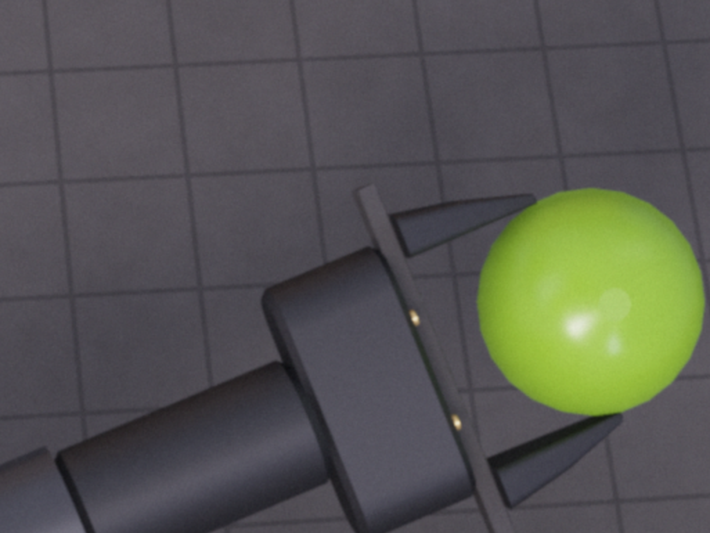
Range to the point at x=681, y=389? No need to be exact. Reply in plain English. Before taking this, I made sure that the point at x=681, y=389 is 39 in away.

The answer is 39 in.

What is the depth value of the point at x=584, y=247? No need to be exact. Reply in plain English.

The camera is 34 in from the point at x=584, y=247.

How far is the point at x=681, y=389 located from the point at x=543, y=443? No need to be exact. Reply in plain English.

Straight line: 5 in.

